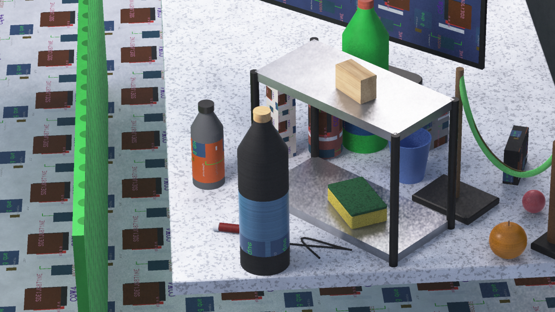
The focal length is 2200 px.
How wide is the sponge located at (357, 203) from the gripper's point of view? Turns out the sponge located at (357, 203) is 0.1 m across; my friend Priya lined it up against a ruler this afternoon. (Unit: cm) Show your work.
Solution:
Actual span ≈ 10.0 cm (from the question)
No estimate is needed, so the answer is 10.0 cm.
